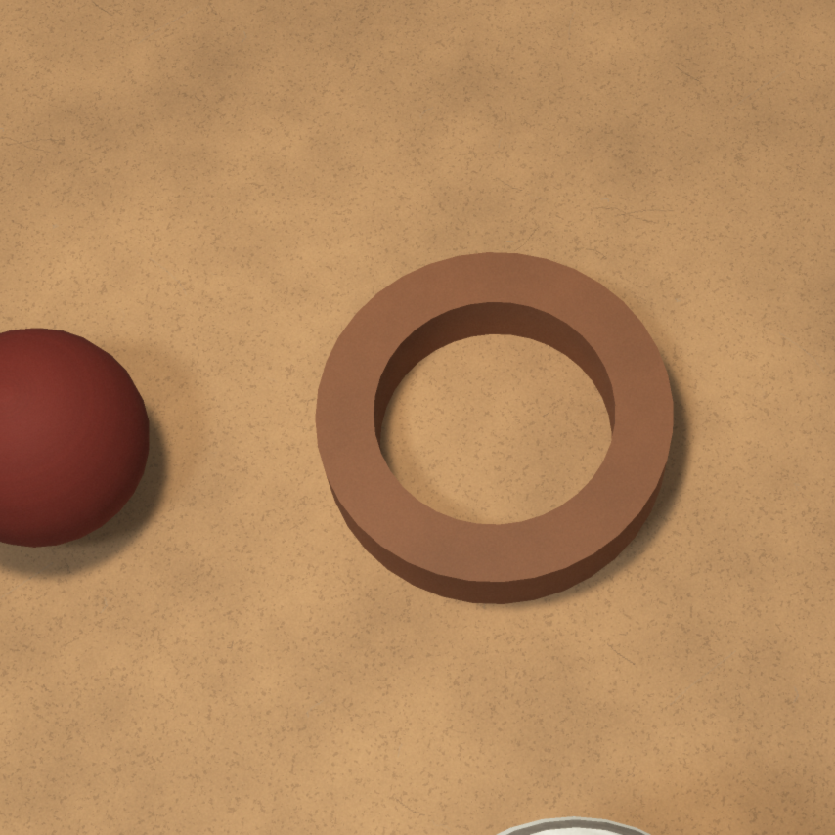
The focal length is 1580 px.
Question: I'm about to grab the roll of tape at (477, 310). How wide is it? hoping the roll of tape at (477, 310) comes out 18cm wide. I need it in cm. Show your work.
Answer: Depth: about 49.5 cm
Edge pixels: (316, 428), (672, 428)
Span in the image = 672 - 316 = 356 px
True span = depth * span in the image / focal length = 49.5 * 356 / 1580 = 11.2 cm
